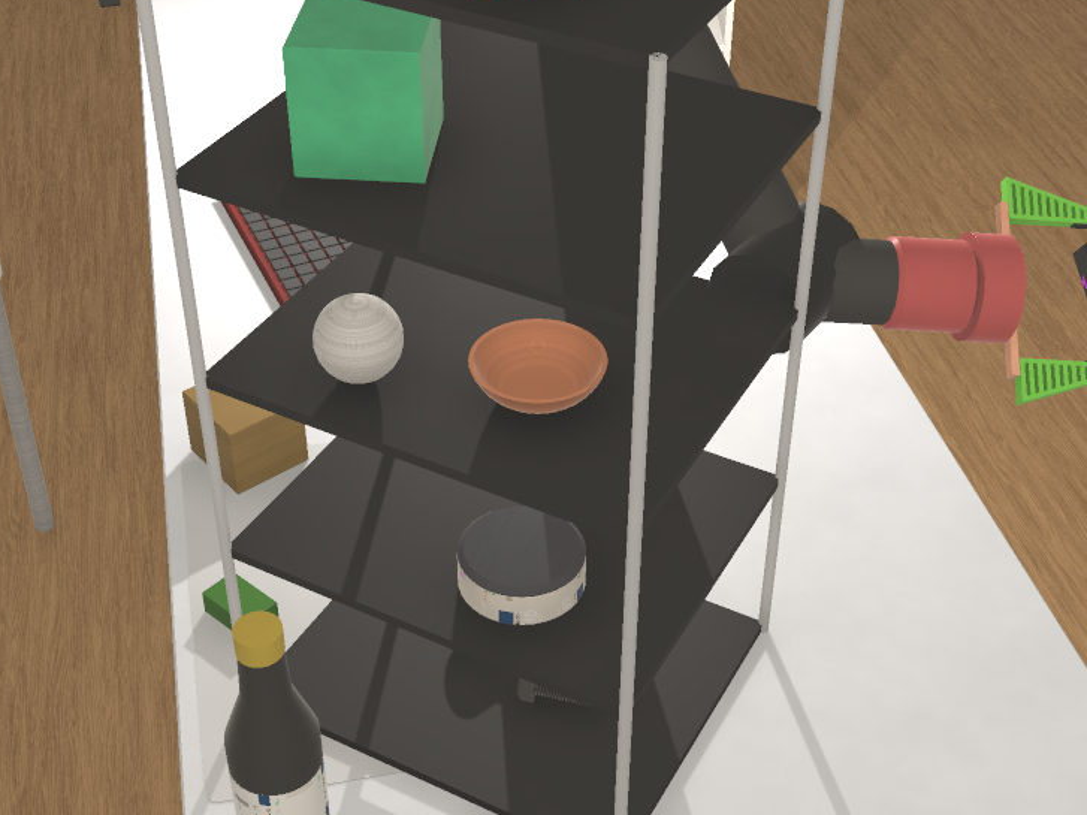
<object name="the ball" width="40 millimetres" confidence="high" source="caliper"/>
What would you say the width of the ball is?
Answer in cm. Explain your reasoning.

Actual size ≈ 4.0 cm (given)
Answer: 4.0 cm
